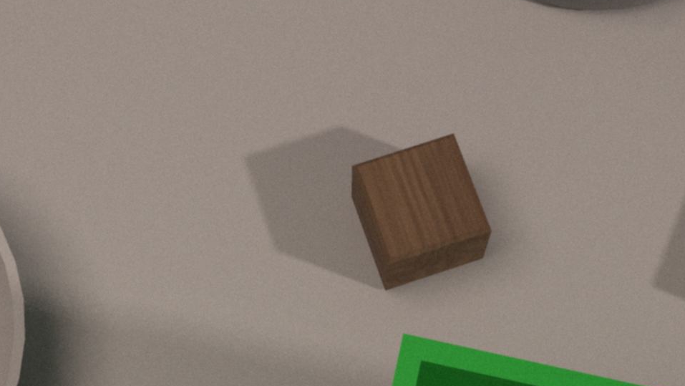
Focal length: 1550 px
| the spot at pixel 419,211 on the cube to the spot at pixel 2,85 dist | 14.6 cm |
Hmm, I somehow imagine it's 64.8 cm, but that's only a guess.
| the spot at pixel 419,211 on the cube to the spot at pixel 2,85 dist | 14.6 cm |
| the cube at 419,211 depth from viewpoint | 45.2 cm |
